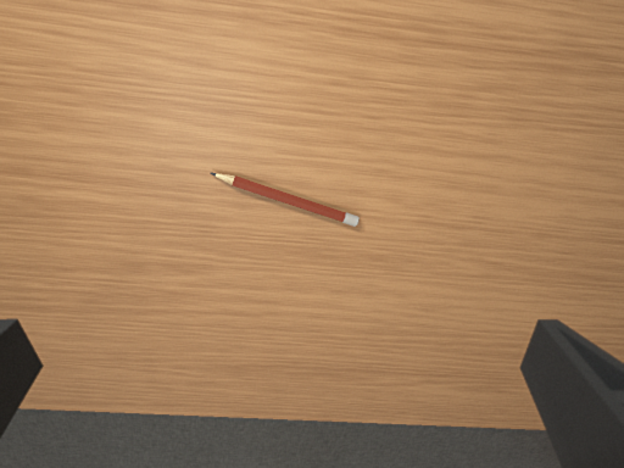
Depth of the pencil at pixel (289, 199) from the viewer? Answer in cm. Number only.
35.9

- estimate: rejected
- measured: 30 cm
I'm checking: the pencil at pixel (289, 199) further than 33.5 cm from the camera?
no

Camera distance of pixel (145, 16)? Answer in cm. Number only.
24

